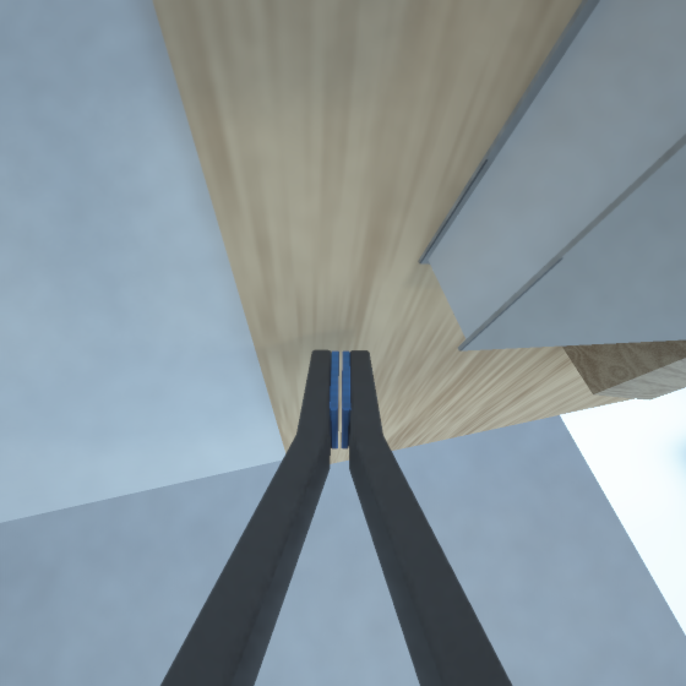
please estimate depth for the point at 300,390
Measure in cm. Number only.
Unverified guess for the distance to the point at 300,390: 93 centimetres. 14.7
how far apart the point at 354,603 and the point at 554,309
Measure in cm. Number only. 49.9
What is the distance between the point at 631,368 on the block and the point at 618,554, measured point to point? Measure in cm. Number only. 51.3
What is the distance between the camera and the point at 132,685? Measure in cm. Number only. 38.4
